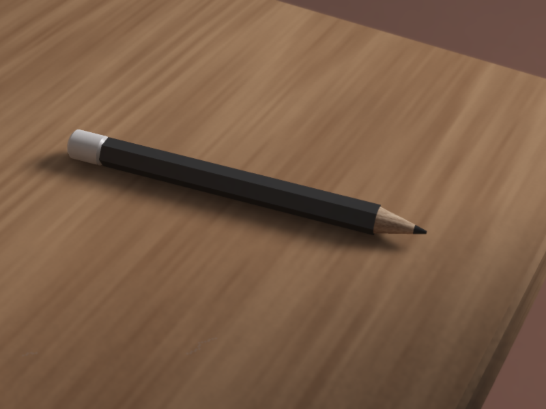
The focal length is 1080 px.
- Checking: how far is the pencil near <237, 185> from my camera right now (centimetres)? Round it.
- 35 cm
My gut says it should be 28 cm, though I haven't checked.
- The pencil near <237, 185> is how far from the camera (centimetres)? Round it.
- 35 cm
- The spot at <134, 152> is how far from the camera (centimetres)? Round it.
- 36 cm
